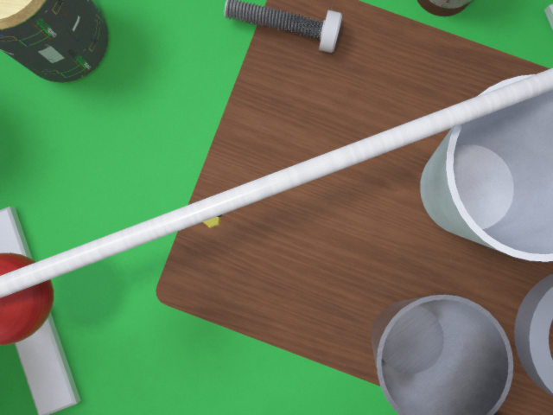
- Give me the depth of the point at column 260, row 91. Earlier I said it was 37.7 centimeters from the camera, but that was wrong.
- 41.6 centimeters.
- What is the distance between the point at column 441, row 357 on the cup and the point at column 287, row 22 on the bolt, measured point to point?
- 28.5 centimeters.
